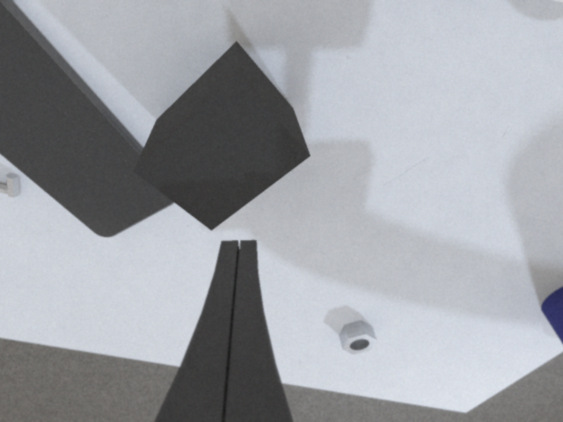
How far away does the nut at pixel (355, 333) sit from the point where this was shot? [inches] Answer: 14
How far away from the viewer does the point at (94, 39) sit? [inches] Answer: 8
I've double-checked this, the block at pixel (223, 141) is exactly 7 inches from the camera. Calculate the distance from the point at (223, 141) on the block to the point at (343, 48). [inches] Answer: 4
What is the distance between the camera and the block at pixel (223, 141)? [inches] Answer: 7
